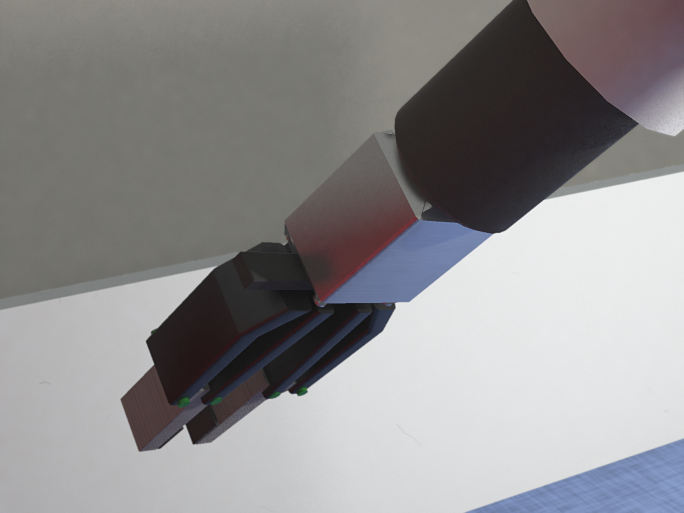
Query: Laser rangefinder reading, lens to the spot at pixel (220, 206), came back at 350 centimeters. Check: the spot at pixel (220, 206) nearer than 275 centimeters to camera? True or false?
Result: False.
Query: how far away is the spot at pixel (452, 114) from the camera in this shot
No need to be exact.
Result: 44 centimeters.
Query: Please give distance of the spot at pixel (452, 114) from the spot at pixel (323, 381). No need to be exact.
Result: 70 centimeters.
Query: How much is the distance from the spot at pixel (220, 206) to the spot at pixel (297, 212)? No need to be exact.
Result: 302 centimeters.
